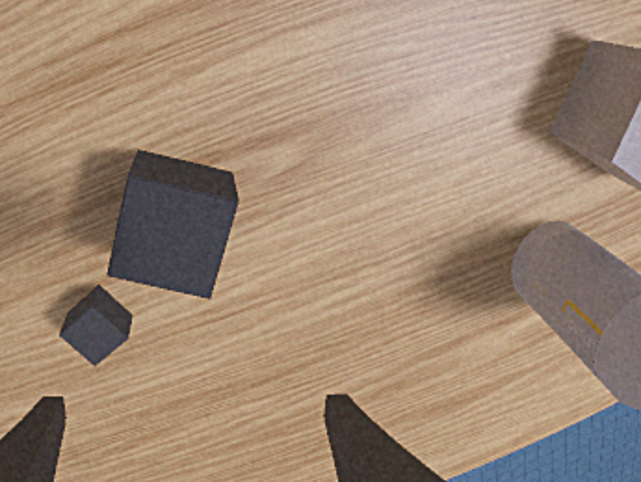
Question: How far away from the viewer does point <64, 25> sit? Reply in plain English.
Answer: 22.1 centimetres or so.

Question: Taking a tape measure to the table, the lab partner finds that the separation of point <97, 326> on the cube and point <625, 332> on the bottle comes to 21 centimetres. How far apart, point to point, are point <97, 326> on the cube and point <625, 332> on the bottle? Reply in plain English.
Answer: It comes to 21 centimetres.

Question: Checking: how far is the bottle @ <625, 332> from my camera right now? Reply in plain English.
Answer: 20.5 centimetres from the camera.

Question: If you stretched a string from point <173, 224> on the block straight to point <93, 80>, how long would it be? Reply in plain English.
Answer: It comes to 7 centimetres.

